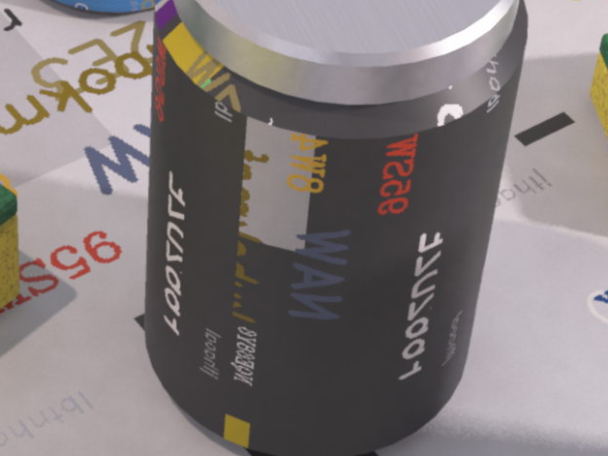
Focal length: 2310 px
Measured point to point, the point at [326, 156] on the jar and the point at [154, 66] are 5.3 centimetres apart.
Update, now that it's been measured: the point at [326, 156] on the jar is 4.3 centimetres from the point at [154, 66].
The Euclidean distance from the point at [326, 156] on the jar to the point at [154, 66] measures 4.3 centimetres.
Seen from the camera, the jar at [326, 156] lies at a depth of 41 centimetres.
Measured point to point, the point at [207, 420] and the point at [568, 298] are 9.2 centimetres apart.
